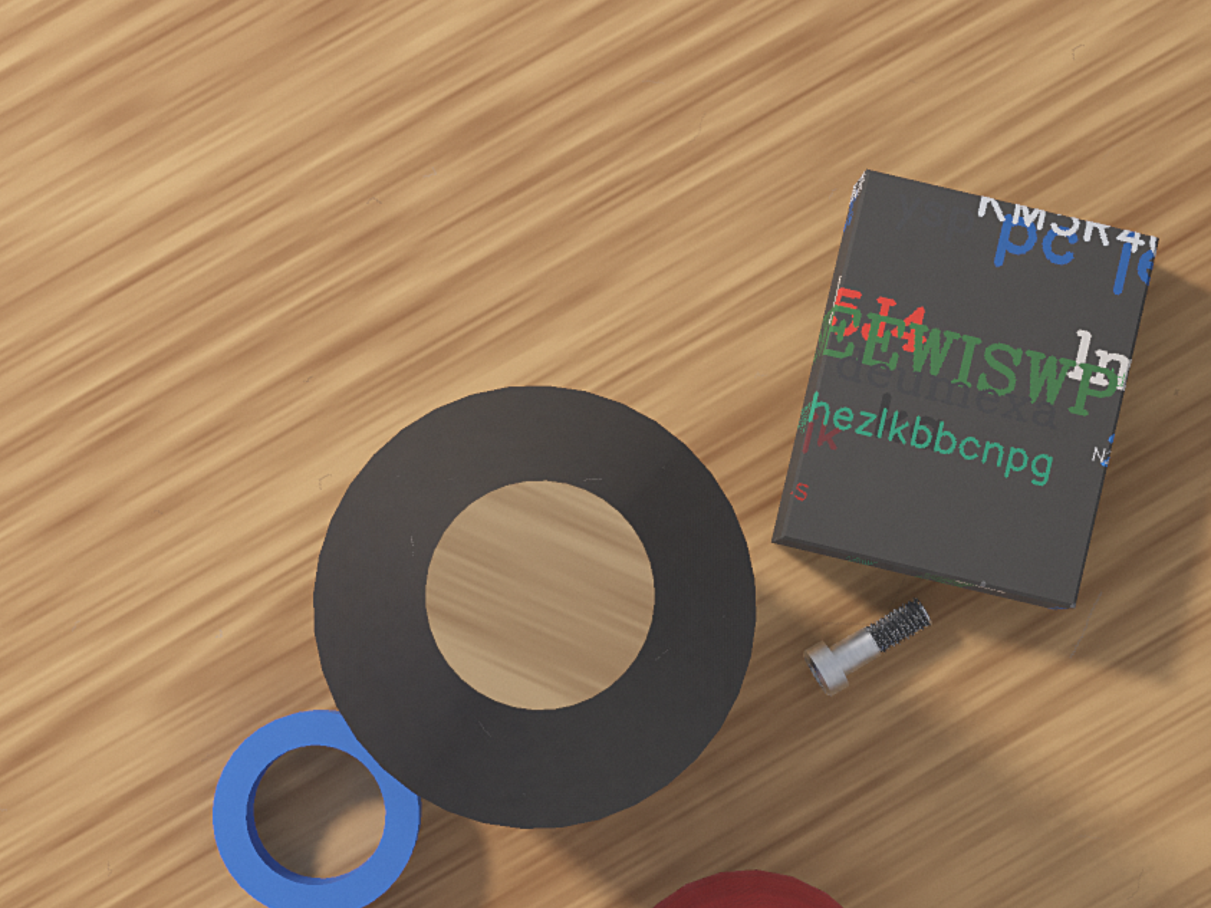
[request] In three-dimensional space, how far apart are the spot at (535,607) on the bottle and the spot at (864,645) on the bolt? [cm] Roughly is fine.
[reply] 30 cm
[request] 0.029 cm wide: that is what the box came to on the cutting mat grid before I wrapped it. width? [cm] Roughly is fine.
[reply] I think there's been a mix-up: it looks like 7 cm, not 0.029 cm.
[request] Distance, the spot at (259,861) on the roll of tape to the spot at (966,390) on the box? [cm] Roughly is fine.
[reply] 19 cm
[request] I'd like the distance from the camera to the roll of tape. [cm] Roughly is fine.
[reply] 65 cm
